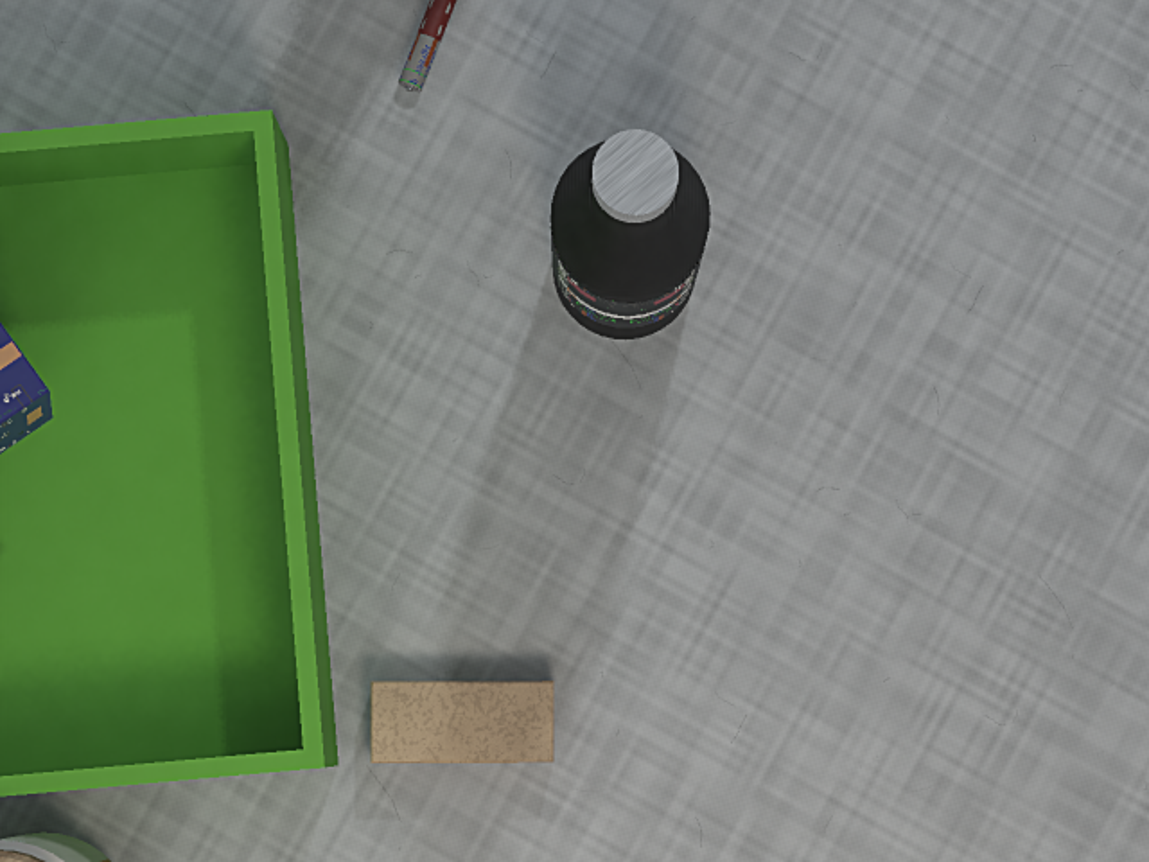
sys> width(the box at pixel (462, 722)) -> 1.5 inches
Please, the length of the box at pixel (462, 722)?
3.4 inches
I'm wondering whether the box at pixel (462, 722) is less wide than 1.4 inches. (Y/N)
N
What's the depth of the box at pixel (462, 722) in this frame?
59.2 inches
